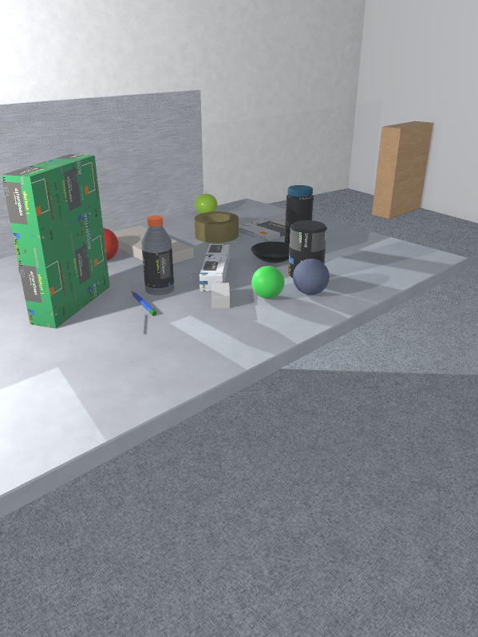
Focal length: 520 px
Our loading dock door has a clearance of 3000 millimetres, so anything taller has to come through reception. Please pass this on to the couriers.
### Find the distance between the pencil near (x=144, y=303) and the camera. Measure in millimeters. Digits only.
953

